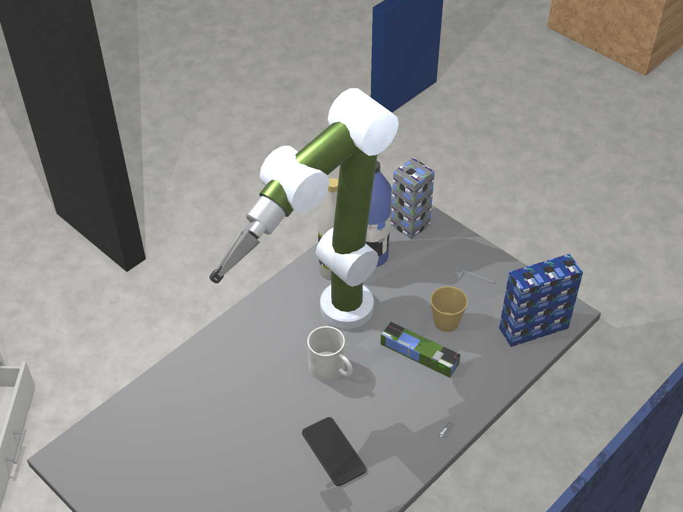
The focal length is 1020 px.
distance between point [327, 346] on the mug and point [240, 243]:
1.5 feet.
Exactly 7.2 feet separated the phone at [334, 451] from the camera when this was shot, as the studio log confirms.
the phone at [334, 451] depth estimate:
7.2 feet.
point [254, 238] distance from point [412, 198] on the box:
2 feet.
